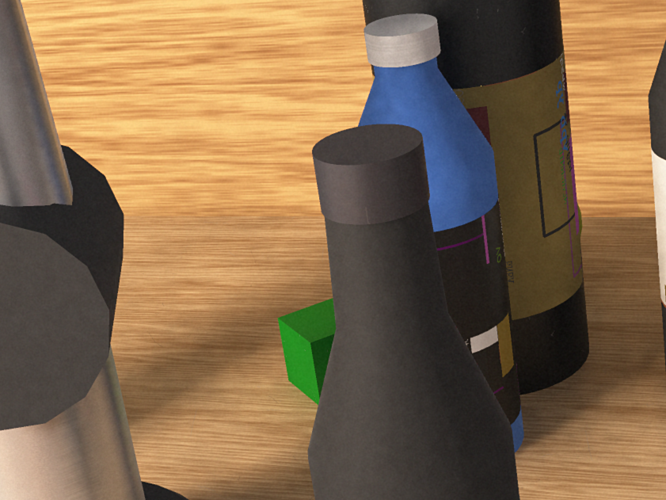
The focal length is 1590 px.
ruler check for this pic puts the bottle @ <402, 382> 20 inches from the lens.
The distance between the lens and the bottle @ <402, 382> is 20 inches.
